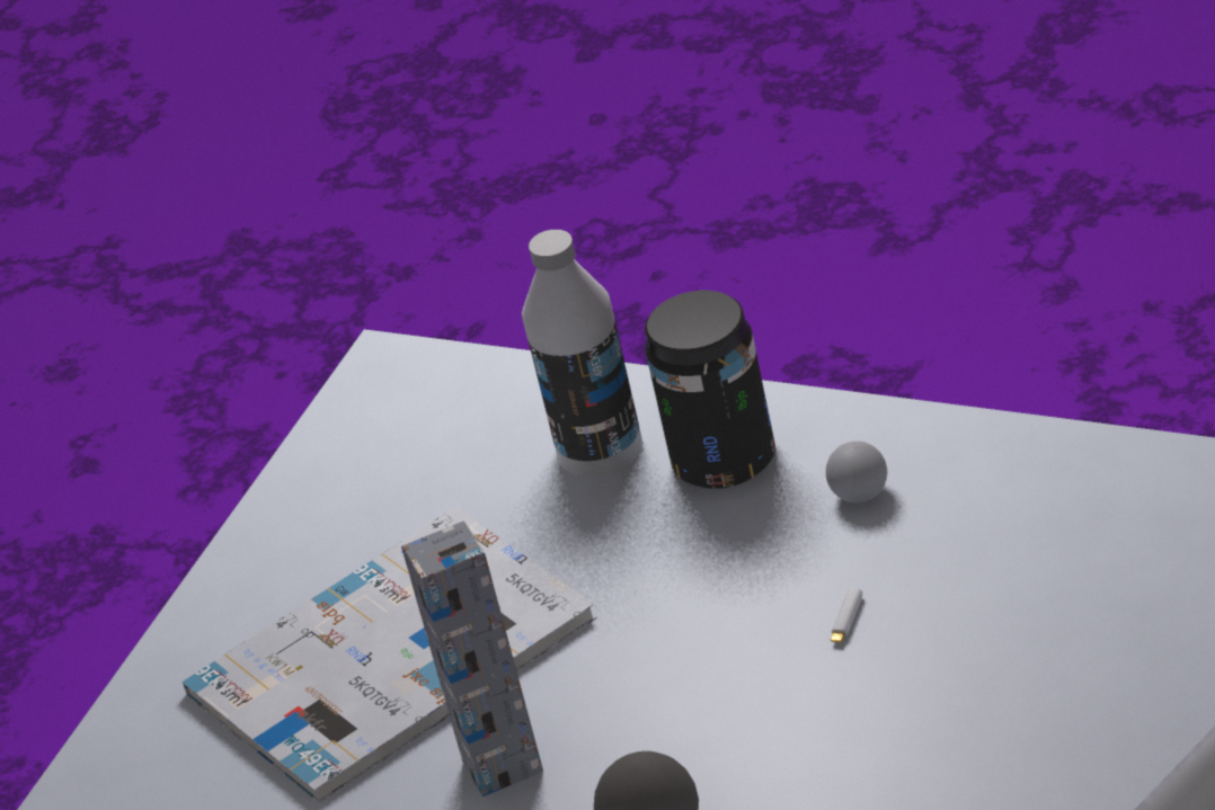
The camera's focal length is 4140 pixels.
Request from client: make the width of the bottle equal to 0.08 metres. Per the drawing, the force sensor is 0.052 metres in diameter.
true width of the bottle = 0.06 metres
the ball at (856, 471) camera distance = 2.83 metres
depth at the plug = 2.76 metres
